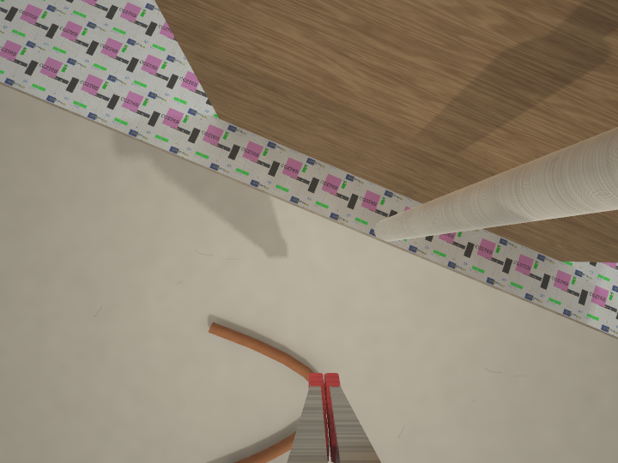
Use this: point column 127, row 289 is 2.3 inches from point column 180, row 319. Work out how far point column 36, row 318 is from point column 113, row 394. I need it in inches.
4 inches
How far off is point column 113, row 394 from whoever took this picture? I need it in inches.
9.8 inches
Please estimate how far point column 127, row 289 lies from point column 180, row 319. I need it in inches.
2.3 inches
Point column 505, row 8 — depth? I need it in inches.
18.6 inches
